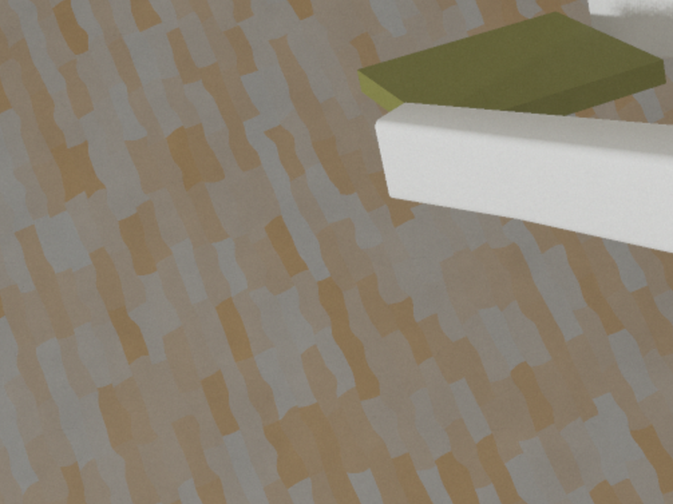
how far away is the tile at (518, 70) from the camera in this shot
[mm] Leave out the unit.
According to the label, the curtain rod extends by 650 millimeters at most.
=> 286
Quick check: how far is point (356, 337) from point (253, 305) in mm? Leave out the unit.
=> 102
